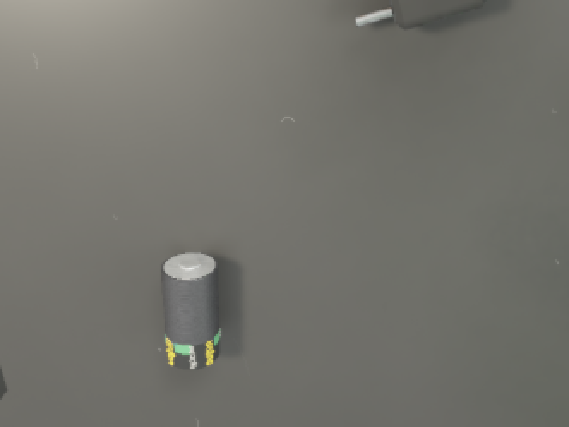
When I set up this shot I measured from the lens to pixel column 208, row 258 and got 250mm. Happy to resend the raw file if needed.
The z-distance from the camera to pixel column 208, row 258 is 250mm.
